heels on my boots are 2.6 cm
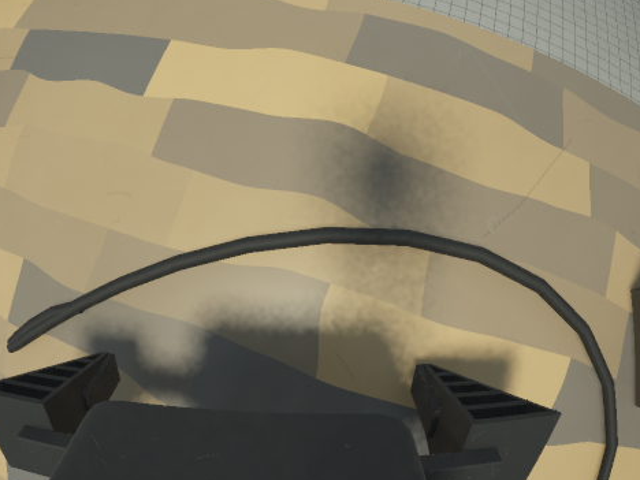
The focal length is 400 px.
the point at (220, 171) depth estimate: 14.9 cm
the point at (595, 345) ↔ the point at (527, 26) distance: 115.6 cm
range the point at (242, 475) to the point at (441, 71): 15.6 cm
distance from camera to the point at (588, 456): 12.9 cm
